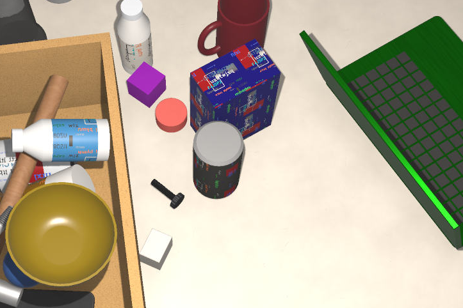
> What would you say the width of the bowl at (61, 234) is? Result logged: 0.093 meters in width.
0.093 meters
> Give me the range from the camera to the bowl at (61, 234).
0.773 meters
